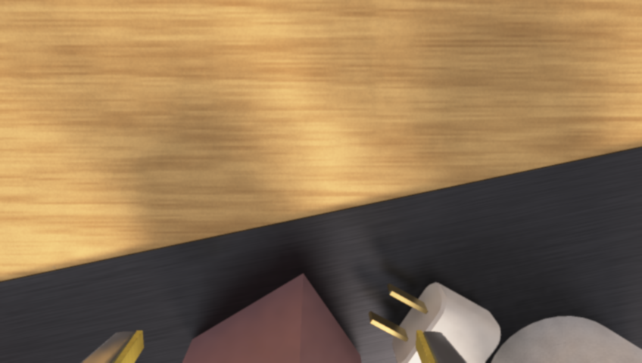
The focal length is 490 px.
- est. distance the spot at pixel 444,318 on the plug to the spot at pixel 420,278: 2.2 cm
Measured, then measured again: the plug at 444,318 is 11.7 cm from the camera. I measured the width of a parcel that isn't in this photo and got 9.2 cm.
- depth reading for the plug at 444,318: 11.7 cm
